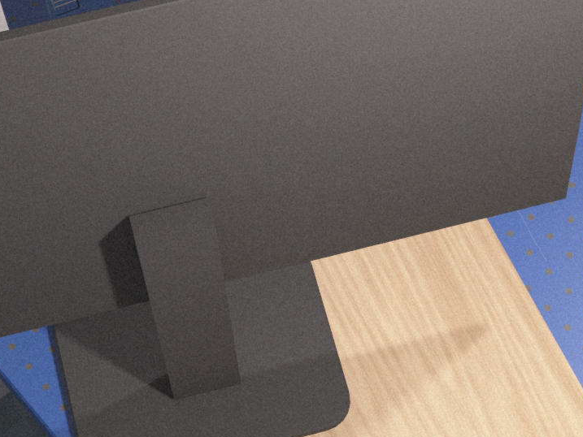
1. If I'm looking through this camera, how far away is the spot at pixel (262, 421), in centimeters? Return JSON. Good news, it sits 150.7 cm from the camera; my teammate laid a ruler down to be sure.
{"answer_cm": 150.7}
